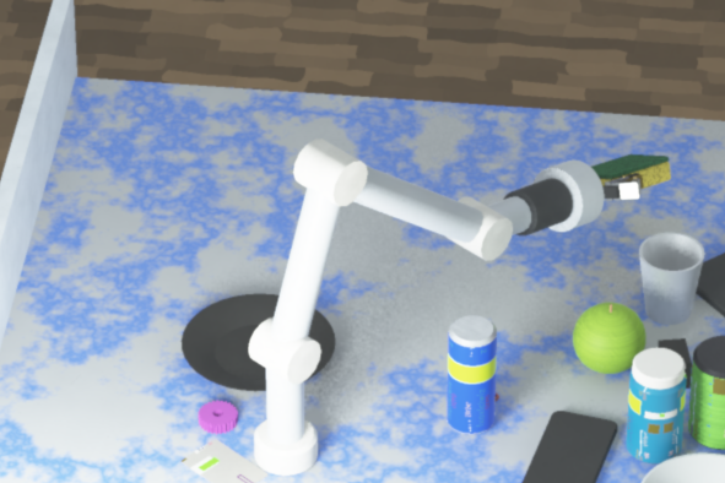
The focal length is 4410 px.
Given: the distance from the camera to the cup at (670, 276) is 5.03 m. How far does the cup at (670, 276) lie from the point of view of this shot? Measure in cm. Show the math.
Distance ~ 503.0 cm, as given
Answer: 503.0 cm
